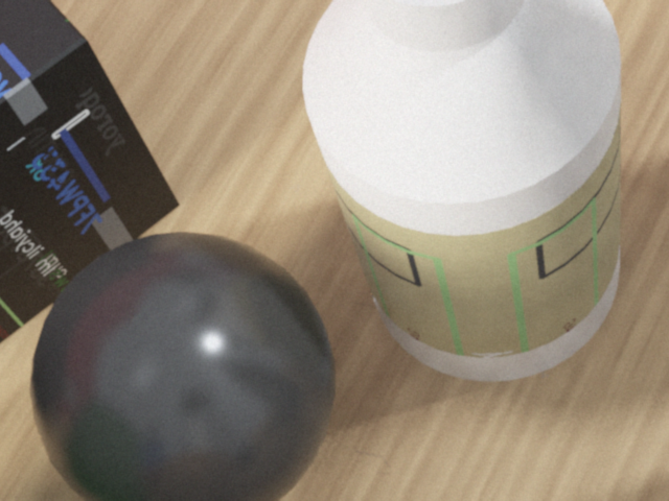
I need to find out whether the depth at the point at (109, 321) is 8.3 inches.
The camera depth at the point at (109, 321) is 11.3 inches.
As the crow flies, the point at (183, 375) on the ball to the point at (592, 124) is 3.7 inches.
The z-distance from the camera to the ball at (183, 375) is 11.1 inches.
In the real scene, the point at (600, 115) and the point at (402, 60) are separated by 1.6 inches, point to point.
